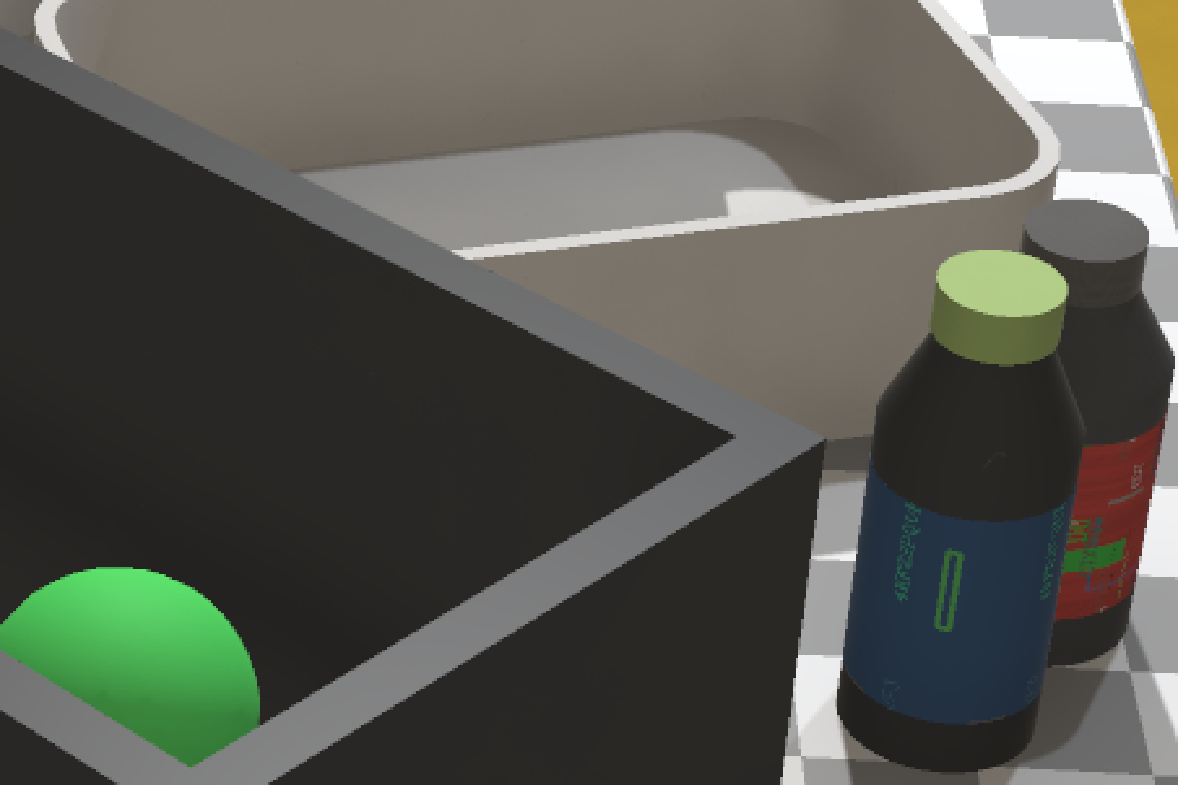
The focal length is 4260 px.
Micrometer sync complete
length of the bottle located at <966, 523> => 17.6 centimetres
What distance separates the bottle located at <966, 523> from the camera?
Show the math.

Physical size: about 17.6 cm (given)
Edges: (928, 771), (1006, 252)
Size in pixels = sqrt((1006 - 928)^2 + (771 - 252)^2) = 525 px
Distance = focal length * physical size / size in pixels = 4260 * 17.6 / 525 = 142.8 cm
